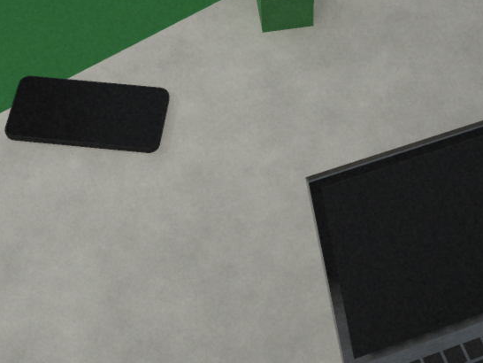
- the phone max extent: 154 millimetres
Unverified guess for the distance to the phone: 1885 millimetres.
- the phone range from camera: 1029 millimetres
